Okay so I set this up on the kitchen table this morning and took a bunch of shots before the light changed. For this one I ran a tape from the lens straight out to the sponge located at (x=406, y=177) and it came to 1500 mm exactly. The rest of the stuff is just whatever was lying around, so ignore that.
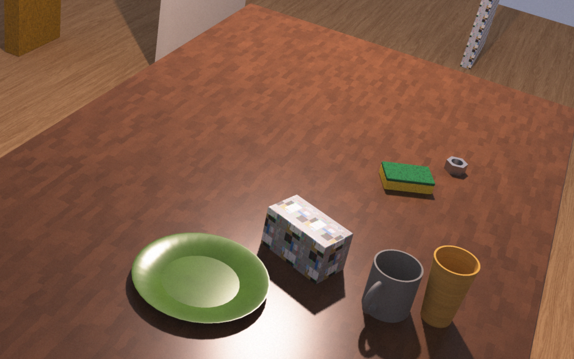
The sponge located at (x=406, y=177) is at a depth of 1500 mm.
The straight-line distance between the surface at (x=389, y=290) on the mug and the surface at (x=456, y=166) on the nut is 511 mm.
